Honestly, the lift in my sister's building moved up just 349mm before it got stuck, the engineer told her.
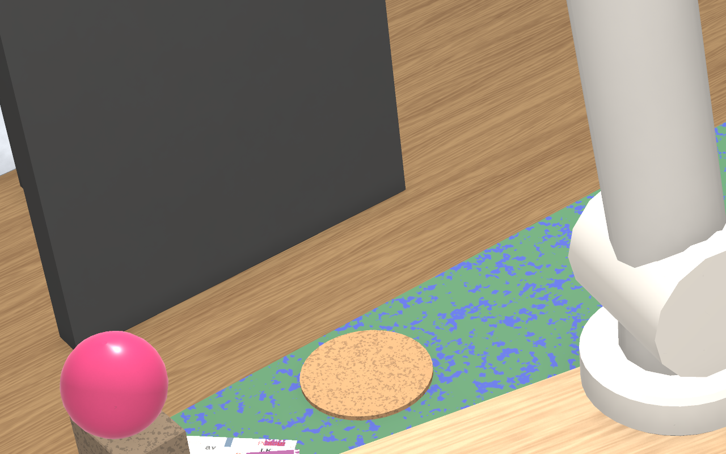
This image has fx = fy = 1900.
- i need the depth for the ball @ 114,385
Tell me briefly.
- The camera sees the ball @ 114,385 at a depth of 1141mm.
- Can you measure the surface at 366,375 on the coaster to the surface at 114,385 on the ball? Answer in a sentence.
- The surface at 366,375 on the coaster and the surface at 114,385 on the ball are 323mm apart.
